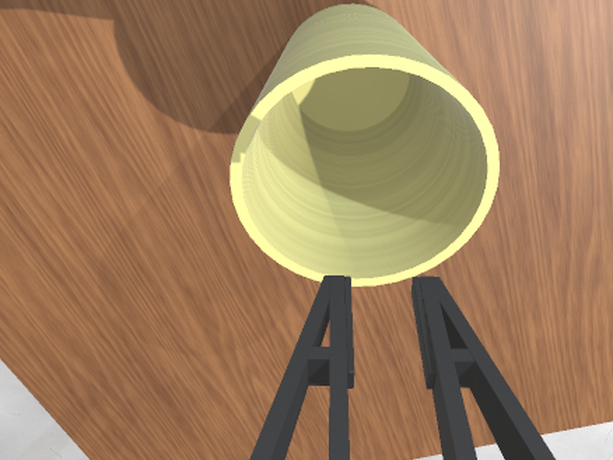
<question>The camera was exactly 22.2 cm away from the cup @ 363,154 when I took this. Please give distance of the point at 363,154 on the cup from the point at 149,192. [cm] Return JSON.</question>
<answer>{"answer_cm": 9.1}</answer>
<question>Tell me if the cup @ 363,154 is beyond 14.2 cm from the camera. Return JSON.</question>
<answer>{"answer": true}</answer>
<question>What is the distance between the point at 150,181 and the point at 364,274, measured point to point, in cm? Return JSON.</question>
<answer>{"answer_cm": 11.2}</answer>
